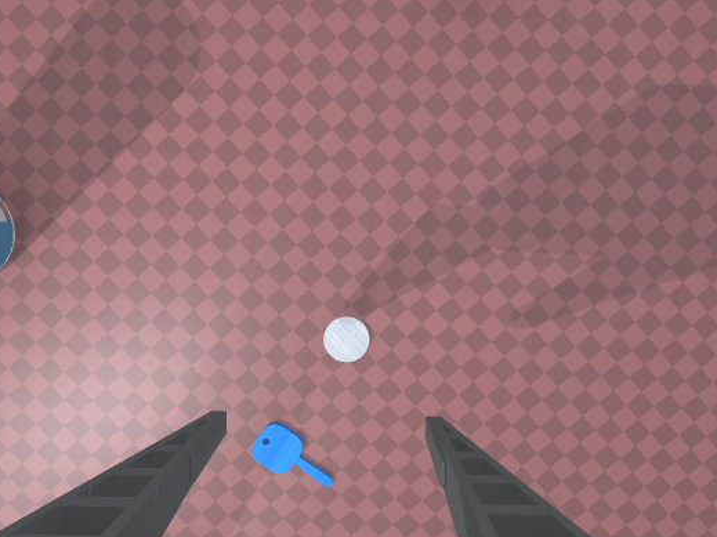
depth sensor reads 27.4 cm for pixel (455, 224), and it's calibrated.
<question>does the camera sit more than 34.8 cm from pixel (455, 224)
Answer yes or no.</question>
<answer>No</answer>
